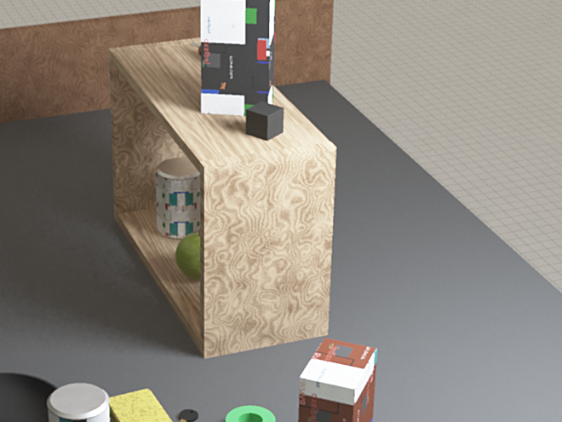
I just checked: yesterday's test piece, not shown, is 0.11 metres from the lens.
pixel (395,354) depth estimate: 2.1 metres
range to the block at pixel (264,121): 2.01 metres
